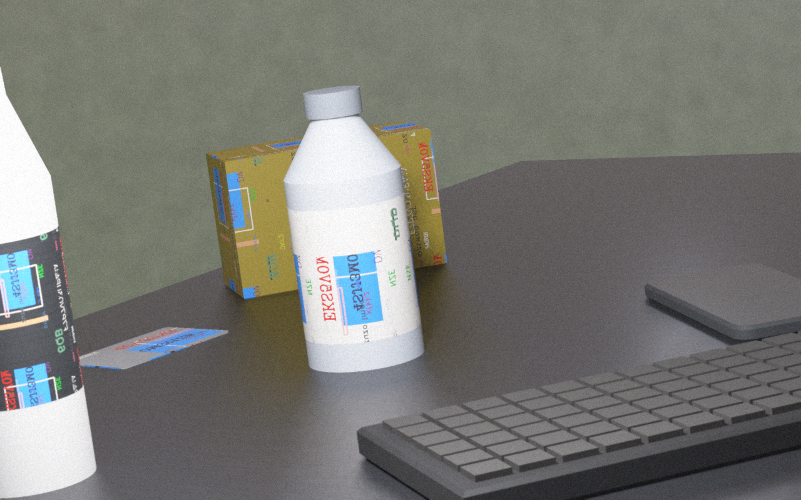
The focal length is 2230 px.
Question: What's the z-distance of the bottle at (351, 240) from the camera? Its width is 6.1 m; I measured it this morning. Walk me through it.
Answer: 6.1 m can't be right, so I'll go by the picture.
Actual size ≈ 6.1 cm
Opposite edges: (291, 236), (407, 221)
Apparent size = √((407 − 291)² + (236 − 221)²) = 117 px
Depth = focal length × actual size / apparent size = 2230 × 6.1 / 117 = 116.3 cm
